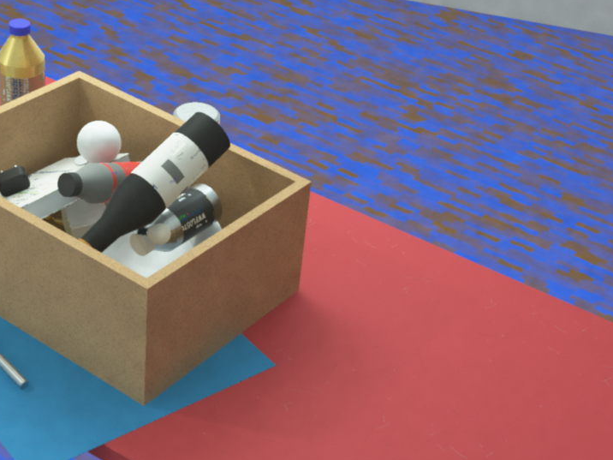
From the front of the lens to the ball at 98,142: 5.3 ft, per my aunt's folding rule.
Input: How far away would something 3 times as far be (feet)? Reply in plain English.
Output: Going by the figure you gave, it's 15.9 ft.
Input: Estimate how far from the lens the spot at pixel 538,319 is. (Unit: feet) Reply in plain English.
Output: Depth: 5.4 ft.
